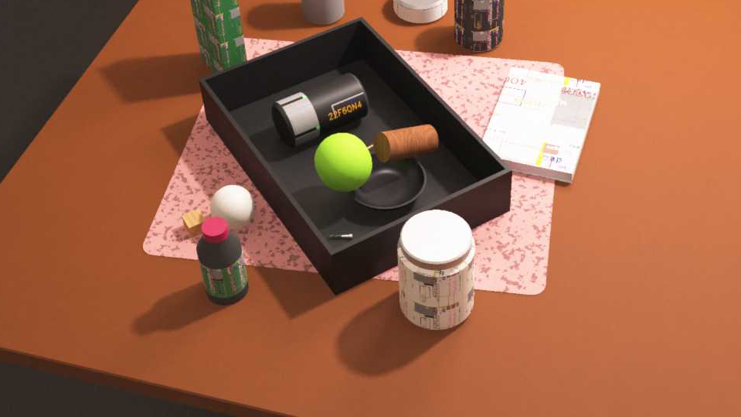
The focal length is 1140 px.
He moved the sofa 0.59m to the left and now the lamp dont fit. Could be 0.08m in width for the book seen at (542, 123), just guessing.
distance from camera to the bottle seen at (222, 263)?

Its depth is about 1.33m.

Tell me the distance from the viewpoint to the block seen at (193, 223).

Roughly 1.45m.

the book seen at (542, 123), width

Around 0.13m, I'd say.

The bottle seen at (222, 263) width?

The bottle seen at (222, 263): about 0.05m.

